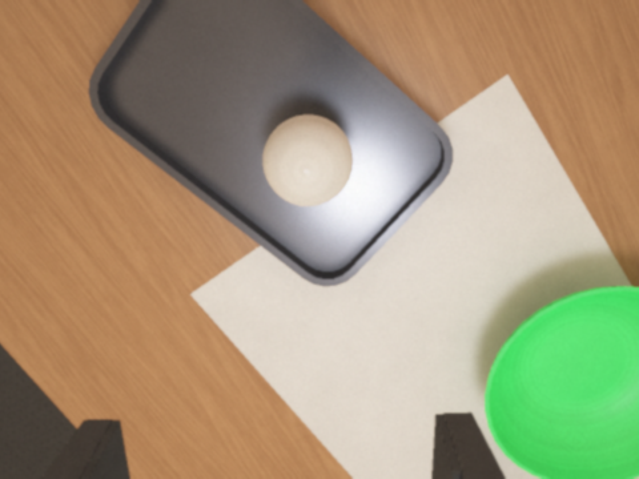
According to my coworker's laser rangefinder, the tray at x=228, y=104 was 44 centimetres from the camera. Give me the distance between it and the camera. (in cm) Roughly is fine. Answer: 44 centimetres.
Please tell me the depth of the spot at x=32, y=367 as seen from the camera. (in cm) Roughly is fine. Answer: Approx. 54 centimetres.
